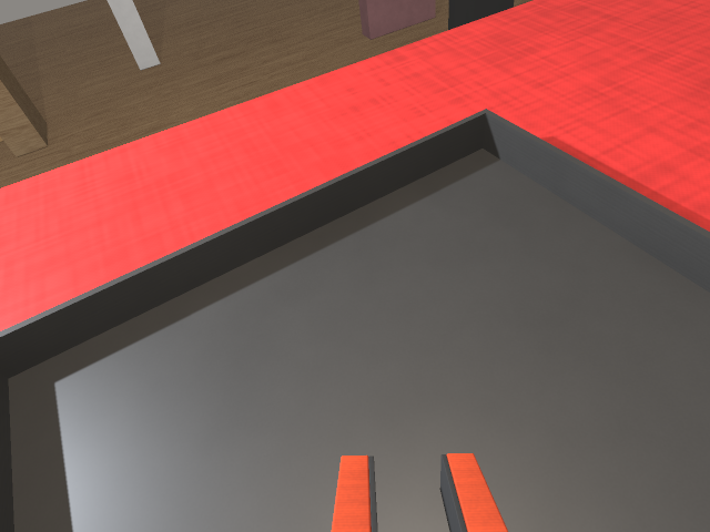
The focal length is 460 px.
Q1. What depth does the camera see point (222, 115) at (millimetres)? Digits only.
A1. 342

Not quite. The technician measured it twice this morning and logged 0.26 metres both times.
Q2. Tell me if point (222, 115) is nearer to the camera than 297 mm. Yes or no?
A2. yes

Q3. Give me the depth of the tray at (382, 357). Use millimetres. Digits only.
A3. 139

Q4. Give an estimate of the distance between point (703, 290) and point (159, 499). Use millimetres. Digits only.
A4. 166

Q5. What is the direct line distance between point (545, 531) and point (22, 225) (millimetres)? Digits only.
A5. 237

